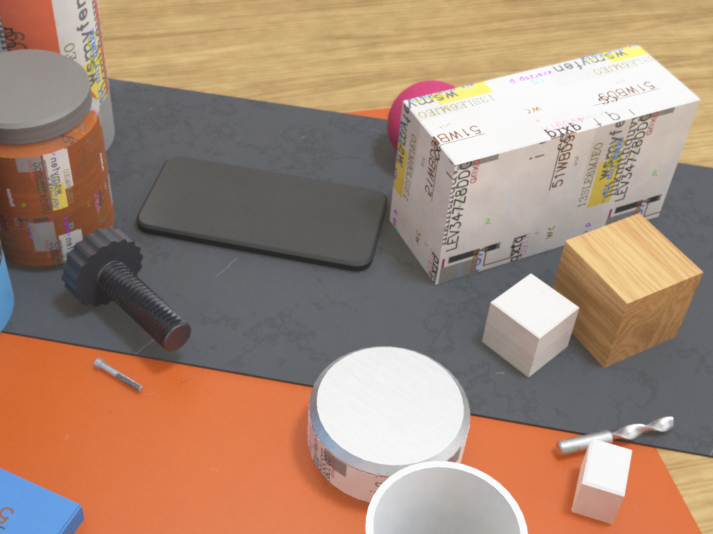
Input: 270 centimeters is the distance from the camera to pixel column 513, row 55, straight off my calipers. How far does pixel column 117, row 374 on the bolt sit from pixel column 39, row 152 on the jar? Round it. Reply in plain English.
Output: Between pixel column 39, row 152 on the jar and pixel column 117, row 374 on the bolt, the distance is 18 centimeters.
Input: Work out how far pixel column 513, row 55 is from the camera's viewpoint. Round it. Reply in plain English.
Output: Along the camera's viewing axis, pixel column 513, row 55 is 270 centimeters out.
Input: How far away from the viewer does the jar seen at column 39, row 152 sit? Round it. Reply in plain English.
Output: Along the camera's viewing axis, the jar seen at column 39, row 152 is 78 centimeters out.
